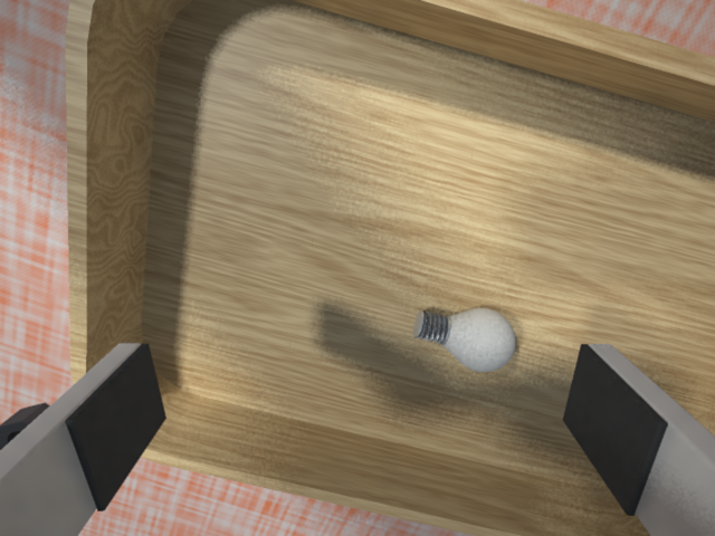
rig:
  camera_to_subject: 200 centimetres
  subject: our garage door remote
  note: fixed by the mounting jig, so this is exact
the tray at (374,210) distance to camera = 14.8 centimetres
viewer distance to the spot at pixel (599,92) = 13.1 centimetres
